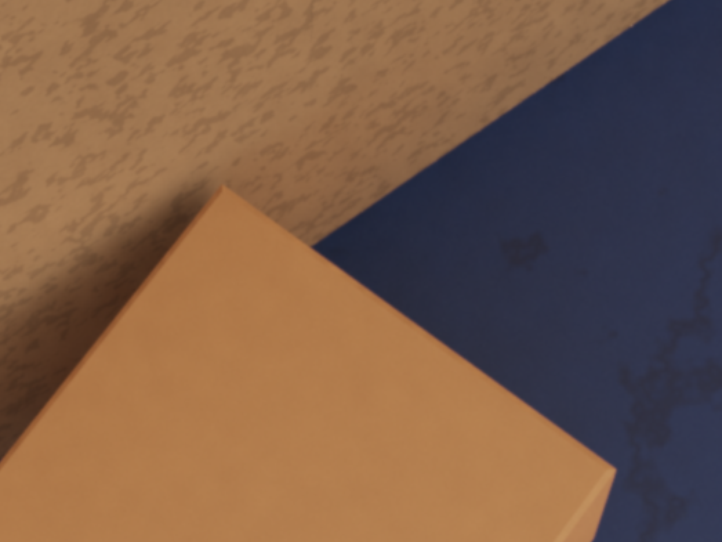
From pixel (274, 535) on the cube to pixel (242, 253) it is 3 centimetres.
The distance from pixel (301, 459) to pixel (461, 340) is 7 centimetres.
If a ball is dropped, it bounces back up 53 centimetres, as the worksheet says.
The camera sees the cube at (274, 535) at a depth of 27 centimetres.
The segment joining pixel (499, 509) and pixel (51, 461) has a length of 5 centimetres.
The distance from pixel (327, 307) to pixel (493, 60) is 6 centimetres.
